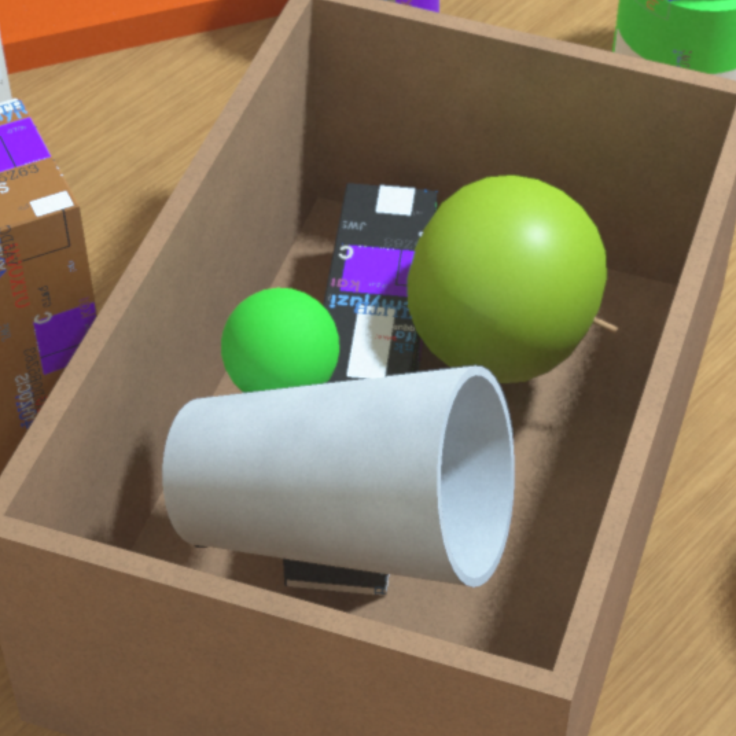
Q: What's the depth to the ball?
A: 66.6 cm
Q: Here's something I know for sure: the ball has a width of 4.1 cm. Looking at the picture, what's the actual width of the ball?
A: 4.1 cm
